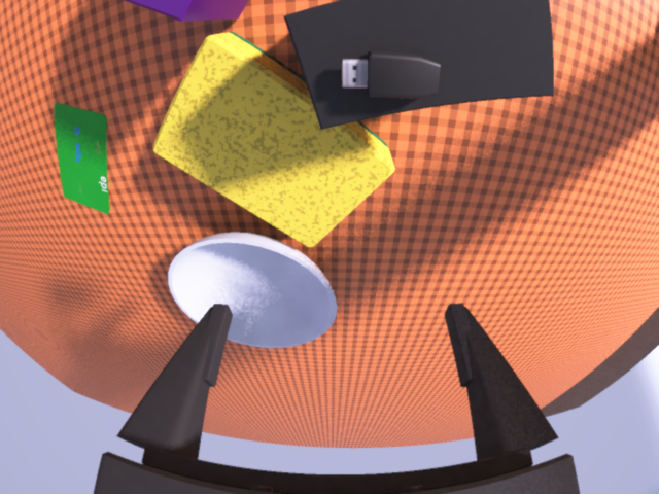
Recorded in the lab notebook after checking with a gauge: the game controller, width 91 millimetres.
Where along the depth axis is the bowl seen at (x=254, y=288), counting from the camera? Around 239 millimetres.
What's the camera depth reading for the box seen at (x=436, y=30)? Around 64 millimetres.
